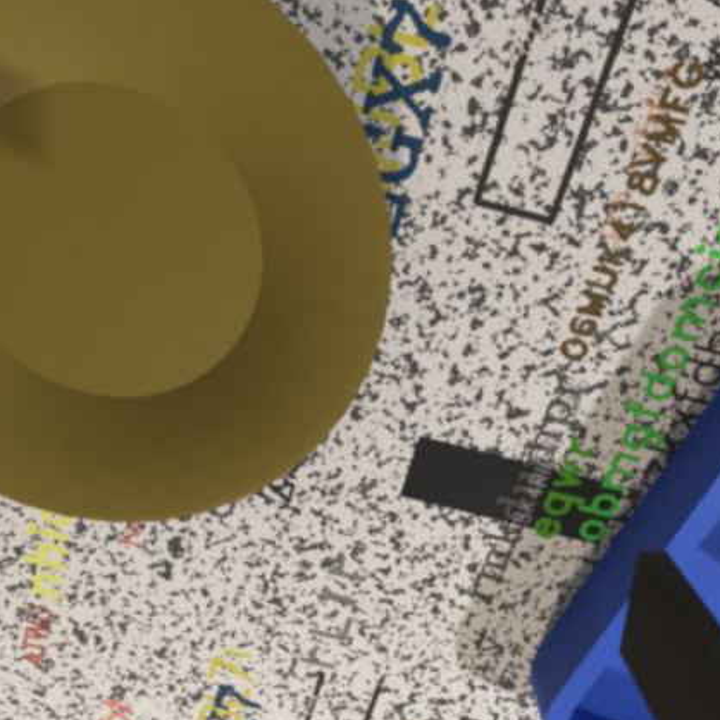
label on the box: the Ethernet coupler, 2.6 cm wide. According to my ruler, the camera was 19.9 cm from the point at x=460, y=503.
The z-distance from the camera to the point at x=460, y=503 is 19.9 cm.
